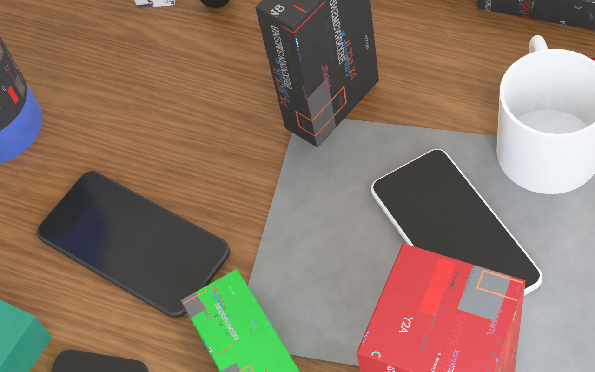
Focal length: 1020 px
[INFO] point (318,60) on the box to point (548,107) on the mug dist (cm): 20.8
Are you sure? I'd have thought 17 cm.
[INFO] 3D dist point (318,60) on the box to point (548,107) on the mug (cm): 20.8
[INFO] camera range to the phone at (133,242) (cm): 85.2
